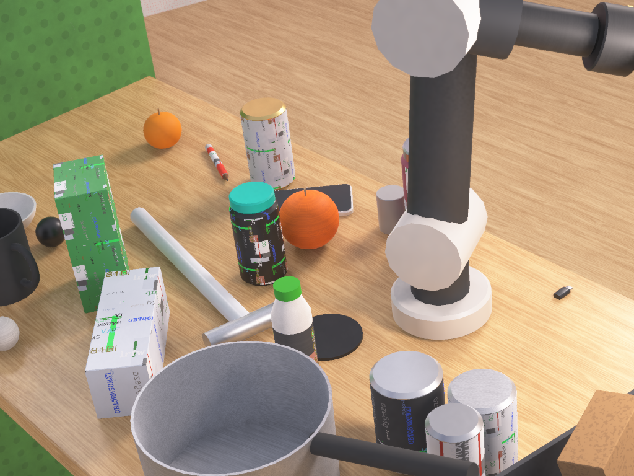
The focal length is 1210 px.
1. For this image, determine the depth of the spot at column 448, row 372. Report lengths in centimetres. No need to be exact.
137 centimetres
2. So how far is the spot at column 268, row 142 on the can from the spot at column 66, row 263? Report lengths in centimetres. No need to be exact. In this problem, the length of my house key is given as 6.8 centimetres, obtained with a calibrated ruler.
33 centimetres
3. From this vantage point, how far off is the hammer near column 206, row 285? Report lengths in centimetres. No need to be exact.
153 centimetres
